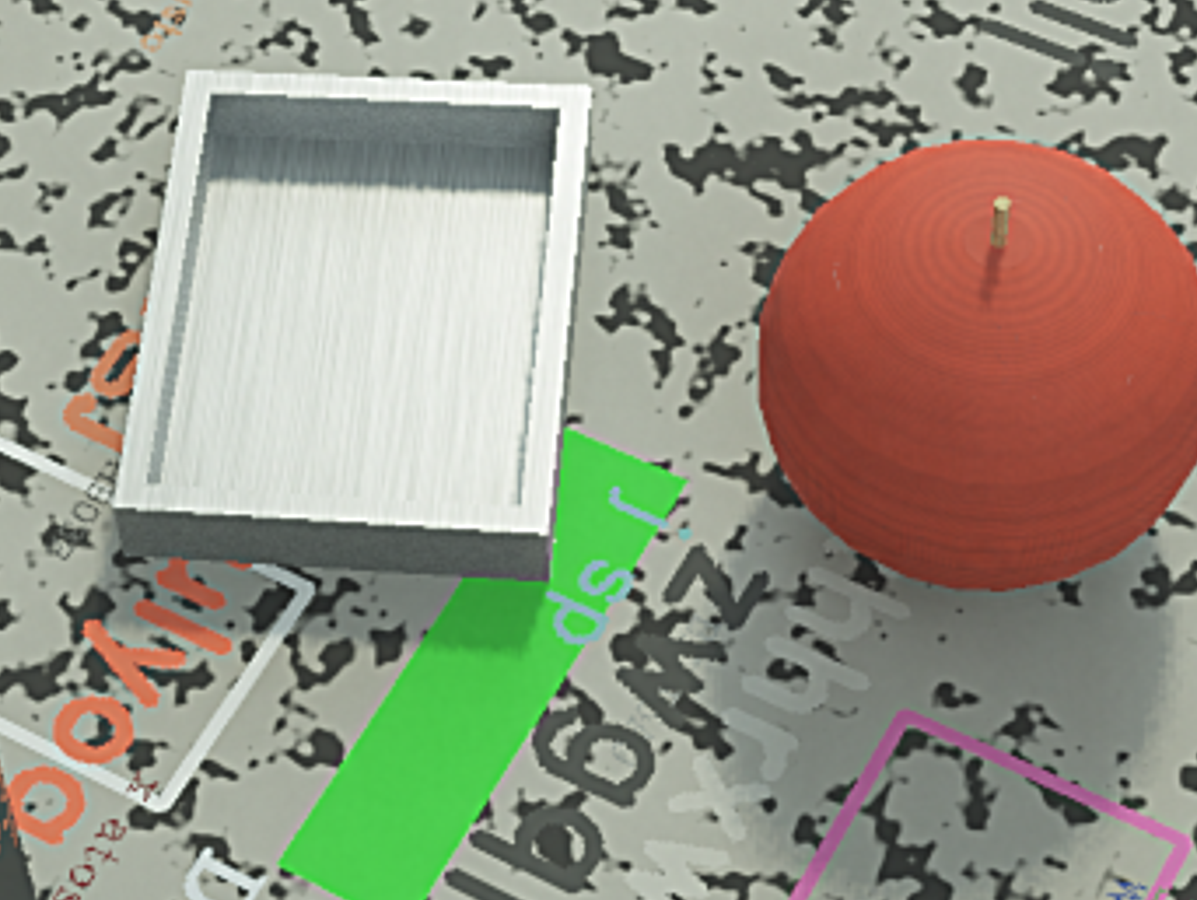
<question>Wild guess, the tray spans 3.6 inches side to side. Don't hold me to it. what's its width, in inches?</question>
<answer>3 inches</answer>
